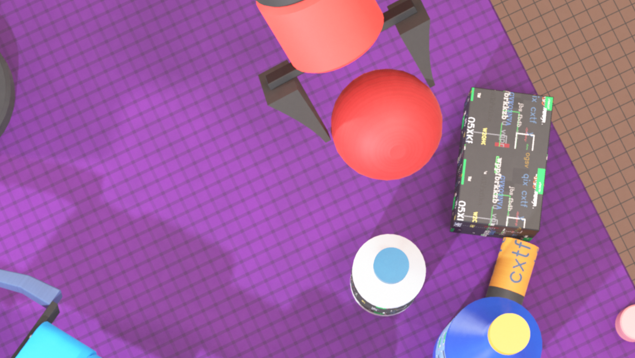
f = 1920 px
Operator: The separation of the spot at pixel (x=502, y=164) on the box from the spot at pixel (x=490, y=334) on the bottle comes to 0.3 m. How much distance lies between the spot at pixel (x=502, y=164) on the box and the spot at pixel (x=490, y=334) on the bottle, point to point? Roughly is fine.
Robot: 0.3 m
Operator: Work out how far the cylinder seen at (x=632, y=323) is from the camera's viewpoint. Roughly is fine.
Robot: 1.8 m
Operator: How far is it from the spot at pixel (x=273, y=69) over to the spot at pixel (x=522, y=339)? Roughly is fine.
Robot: 0.3 m
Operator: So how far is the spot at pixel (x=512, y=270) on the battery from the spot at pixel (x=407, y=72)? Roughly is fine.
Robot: 0.2 m
